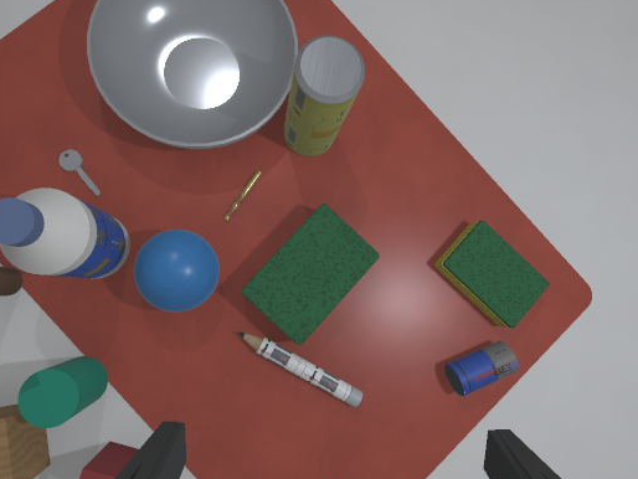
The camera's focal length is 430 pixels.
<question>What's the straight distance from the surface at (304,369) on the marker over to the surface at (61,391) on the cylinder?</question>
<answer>About 205 mm</answer>
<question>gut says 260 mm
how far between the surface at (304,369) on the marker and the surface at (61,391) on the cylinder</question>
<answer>About 205 mm</answer>
